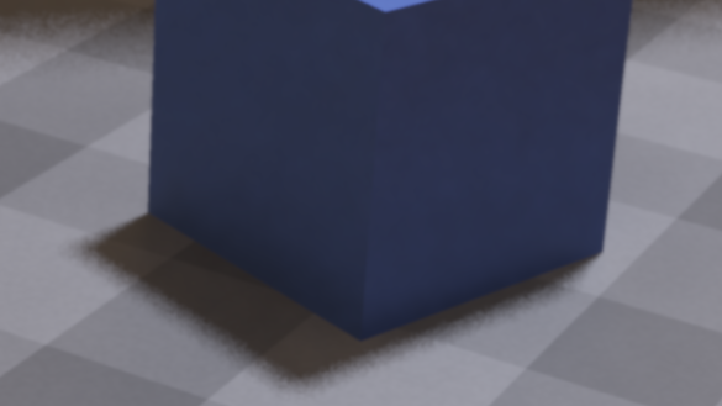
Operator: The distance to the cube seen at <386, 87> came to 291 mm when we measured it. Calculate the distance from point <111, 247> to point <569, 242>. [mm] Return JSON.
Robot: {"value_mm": 61}
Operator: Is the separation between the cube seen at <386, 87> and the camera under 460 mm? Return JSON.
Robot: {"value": true}
